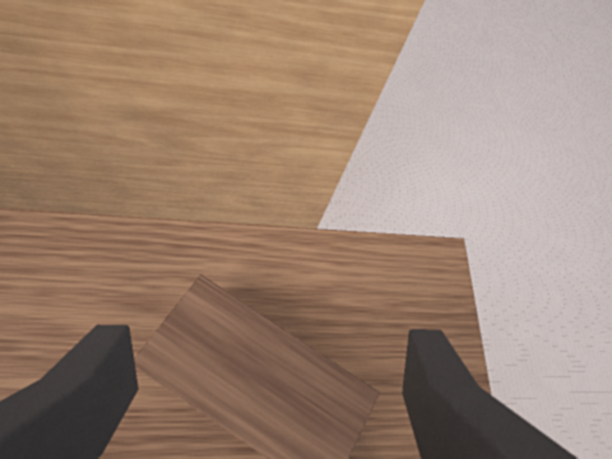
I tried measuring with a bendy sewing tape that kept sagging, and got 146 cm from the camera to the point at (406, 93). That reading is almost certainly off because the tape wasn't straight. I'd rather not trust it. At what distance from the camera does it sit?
163 cm
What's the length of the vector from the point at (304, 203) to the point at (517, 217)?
99 cm
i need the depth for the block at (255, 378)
19 cm
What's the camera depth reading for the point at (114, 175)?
74 cm
